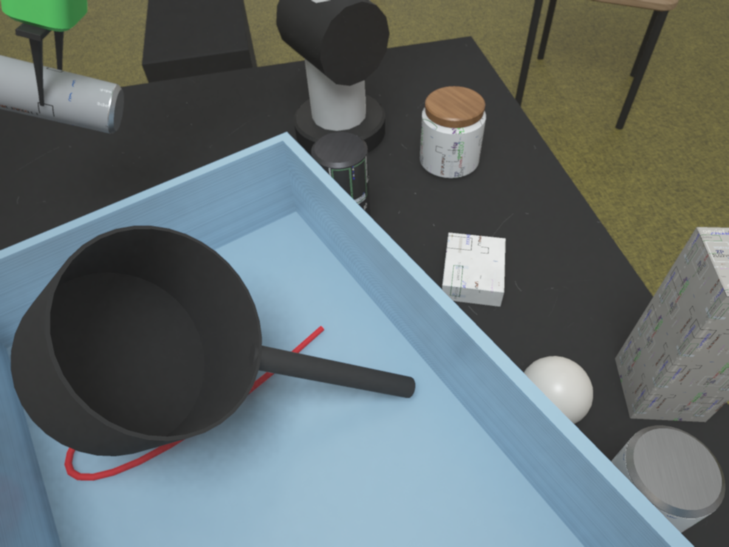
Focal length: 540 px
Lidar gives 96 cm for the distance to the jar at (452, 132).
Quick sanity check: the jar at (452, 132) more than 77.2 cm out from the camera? Yes
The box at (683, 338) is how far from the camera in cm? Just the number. 59.5
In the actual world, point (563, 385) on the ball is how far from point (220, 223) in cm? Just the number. 59.2
